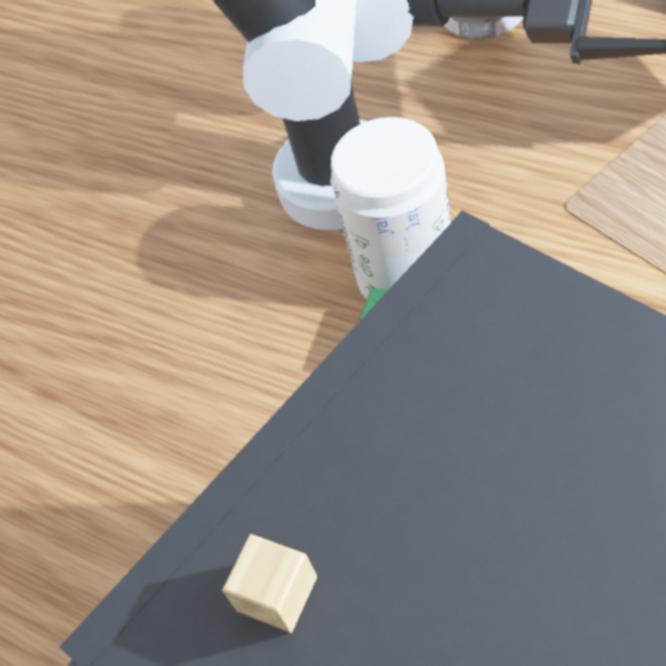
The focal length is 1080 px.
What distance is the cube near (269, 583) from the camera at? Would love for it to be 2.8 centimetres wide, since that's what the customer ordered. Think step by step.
True span: about 3.1 cm
Edge pixels: (235, 566), (305, 598)
Span in pixels = sqrt((305 - 235)^2 + (598 - 566)^2) = 77 px
Depth = focal length * true span / span in pixels = 1080 * 3.1 / 77 = 43.5 cm
